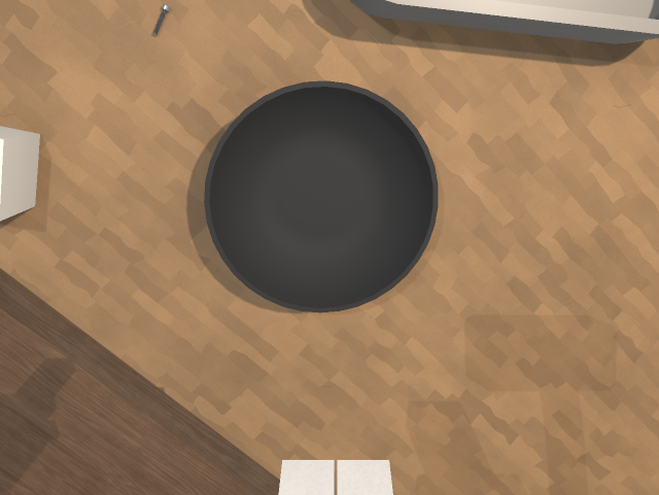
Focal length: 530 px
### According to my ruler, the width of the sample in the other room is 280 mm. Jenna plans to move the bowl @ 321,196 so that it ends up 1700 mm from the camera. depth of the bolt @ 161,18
299 mm

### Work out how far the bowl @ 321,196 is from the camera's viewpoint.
332 mm

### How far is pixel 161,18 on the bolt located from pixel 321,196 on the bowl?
136 mm

